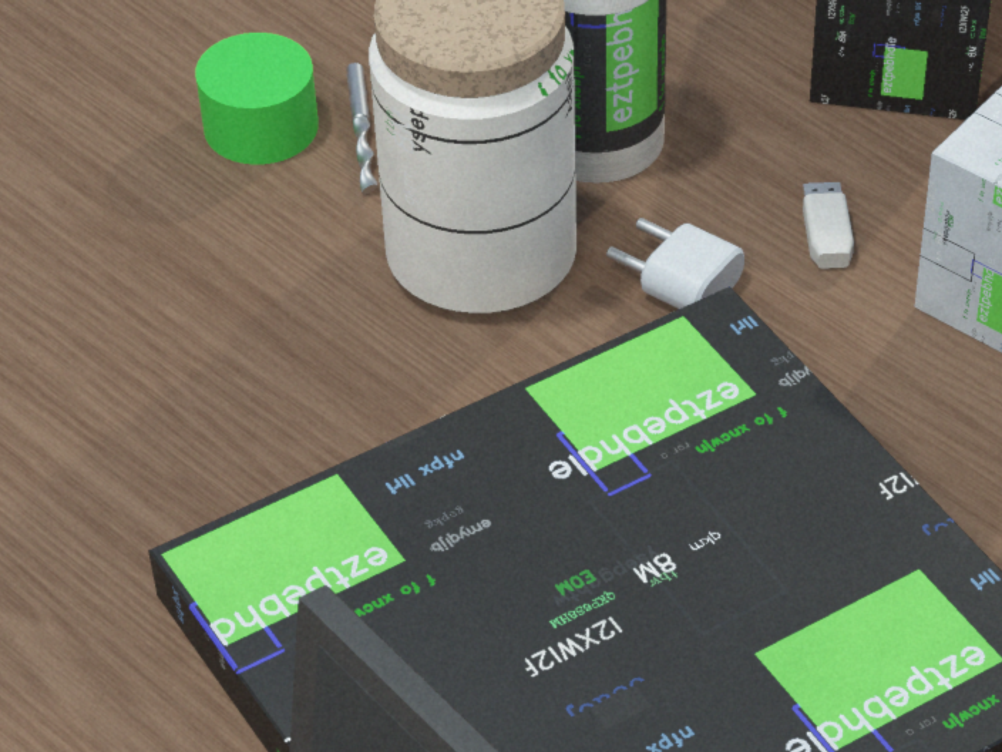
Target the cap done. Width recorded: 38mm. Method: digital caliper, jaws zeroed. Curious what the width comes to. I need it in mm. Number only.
38
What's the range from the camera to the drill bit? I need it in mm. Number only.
970
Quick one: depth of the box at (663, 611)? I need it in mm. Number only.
814
